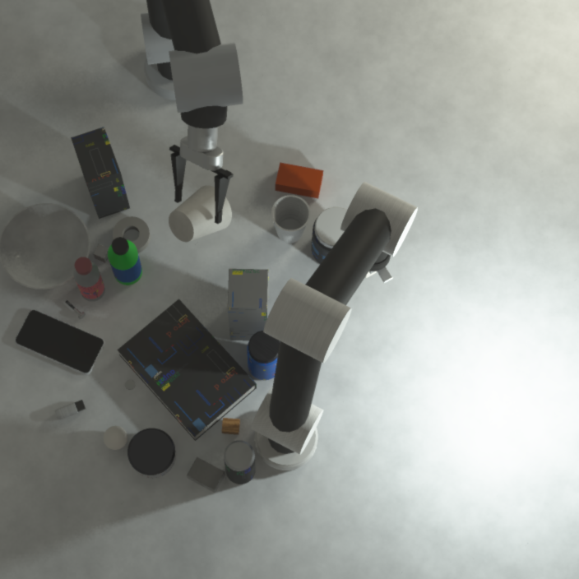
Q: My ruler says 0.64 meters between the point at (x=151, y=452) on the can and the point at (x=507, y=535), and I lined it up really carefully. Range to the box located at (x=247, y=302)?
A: Approximately 2.2 meters.
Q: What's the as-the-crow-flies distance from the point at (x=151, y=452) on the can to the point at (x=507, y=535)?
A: 0.64 meters.
